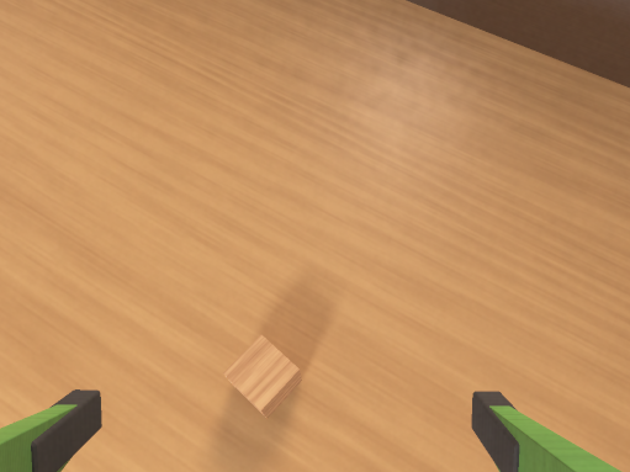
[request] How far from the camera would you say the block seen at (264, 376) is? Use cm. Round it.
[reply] roughly 22 cm
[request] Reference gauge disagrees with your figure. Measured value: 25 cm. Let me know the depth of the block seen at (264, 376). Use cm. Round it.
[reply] 25 cm
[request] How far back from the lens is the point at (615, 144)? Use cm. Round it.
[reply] roughly 35 cm
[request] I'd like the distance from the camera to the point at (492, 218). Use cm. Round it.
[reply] roughly 32 cm
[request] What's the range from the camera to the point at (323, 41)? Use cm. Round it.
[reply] roughly 41 cm
